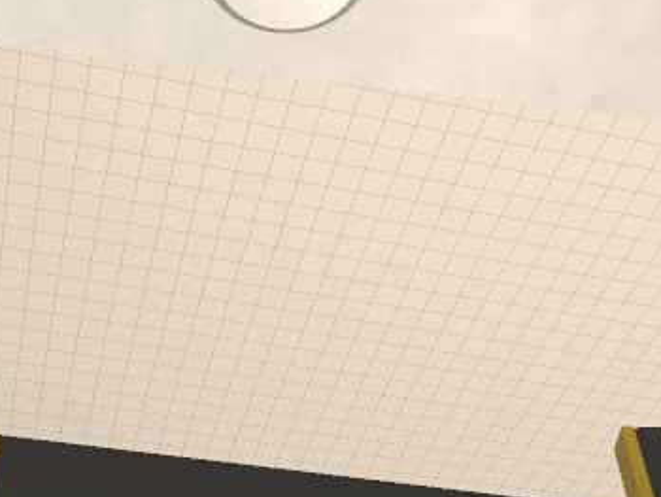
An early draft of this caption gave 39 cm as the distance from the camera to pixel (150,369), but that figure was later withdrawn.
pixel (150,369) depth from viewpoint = 64 cm
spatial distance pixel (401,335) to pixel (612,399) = 16 cm
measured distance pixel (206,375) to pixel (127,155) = 18 cm
